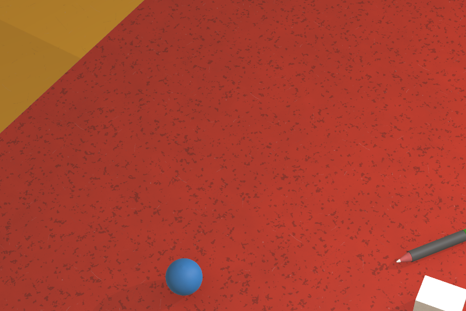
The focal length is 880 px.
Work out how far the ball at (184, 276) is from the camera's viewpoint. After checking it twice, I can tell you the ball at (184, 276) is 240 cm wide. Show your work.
240 cm can't be right, so I'll go by the picture.
Physical size ≈ 4.2 cm
Edge pixels: (165, 276), (202, 276)
Apparent size = 202 - 165 = 37 px
Depth = focal length · physical size / apparent size = 880 · 4.2 / 37 = 99.9 cm
